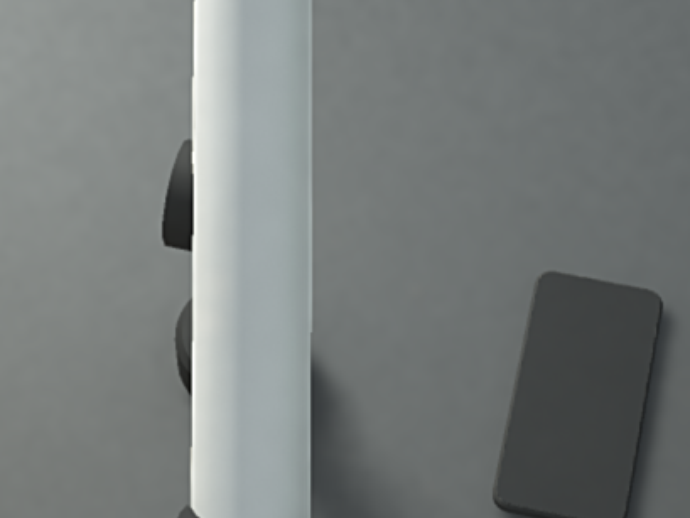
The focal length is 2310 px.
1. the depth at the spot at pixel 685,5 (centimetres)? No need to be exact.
137 centimetres
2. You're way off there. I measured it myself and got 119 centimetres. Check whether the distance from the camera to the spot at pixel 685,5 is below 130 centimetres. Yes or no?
yes
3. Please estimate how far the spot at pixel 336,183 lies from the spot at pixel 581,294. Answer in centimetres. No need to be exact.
13 centimetres
